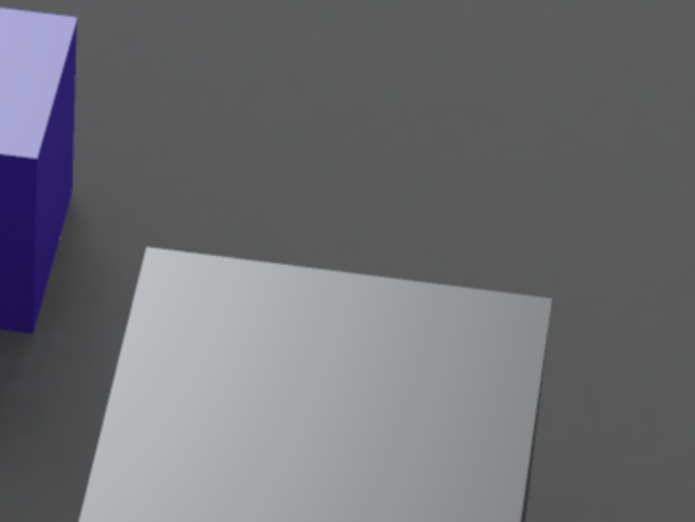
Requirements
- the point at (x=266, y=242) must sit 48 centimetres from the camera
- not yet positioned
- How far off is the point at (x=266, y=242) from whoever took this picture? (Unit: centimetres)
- approx. 51.3 centimetres
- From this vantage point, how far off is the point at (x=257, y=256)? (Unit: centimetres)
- approx. 51.1 centimetres
